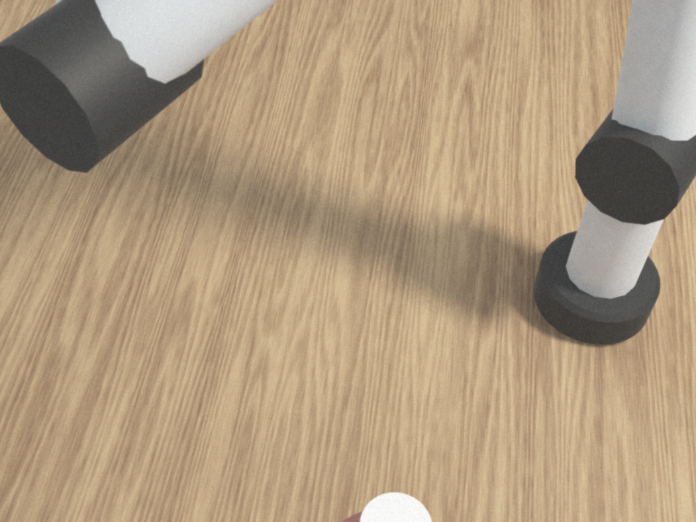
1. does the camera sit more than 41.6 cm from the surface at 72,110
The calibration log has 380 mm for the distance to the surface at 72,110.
nope
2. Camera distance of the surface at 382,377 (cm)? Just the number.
65.3
